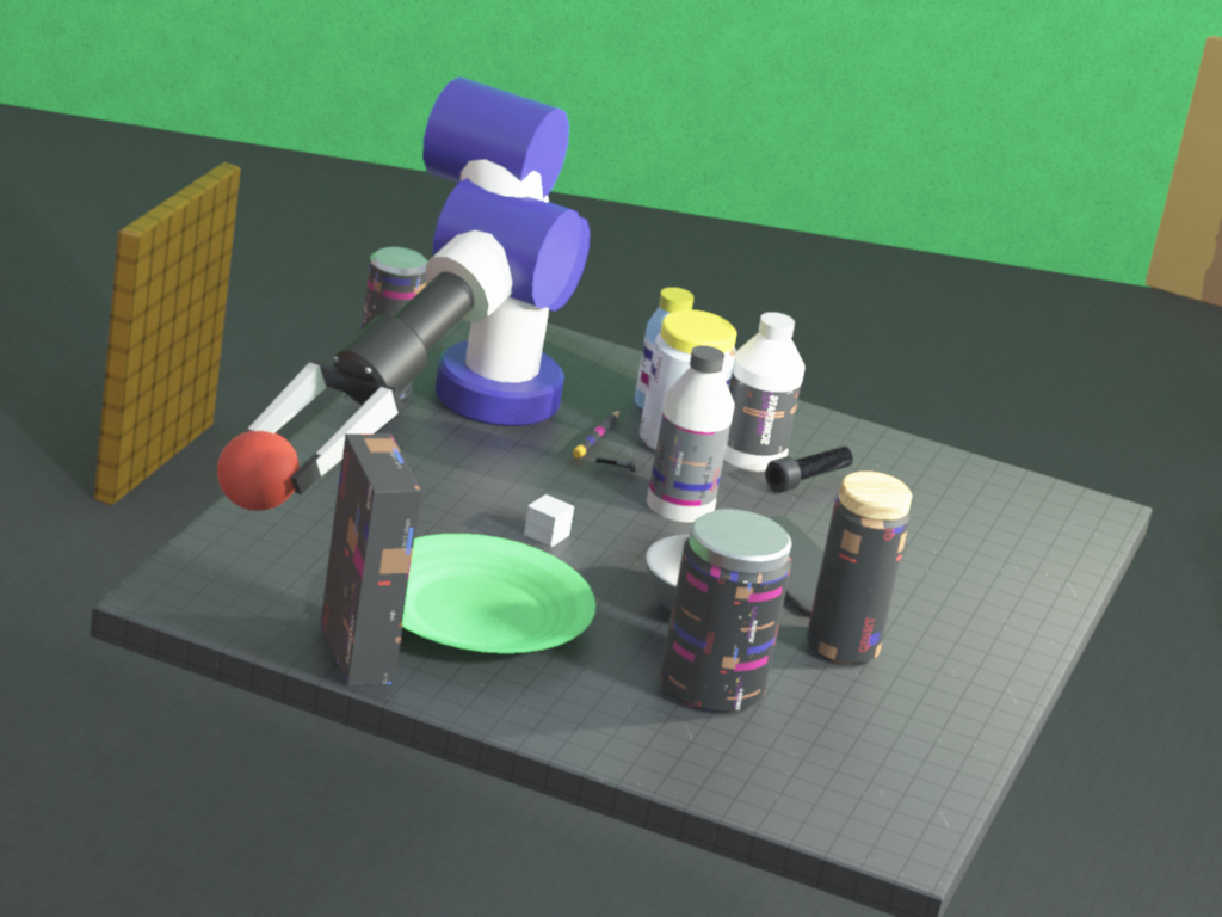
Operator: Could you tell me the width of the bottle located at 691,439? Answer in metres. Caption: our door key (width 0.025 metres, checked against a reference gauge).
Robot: 0.06 metres
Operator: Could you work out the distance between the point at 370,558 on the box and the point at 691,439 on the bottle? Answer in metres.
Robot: 0.43 metres
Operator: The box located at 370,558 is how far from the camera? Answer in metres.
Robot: 2.44 metres
